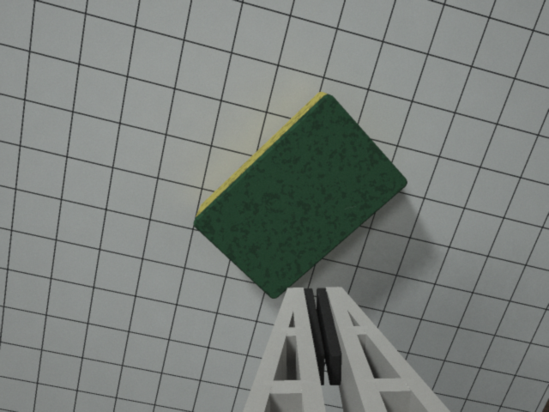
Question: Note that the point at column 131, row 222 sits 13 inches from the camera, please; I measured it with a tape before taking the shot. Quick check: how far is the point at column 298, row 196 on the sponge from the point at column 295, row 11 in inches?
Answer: 4.6 inches.

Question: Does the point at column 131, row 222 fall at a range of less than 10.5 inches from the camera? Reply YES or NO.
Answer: NO.

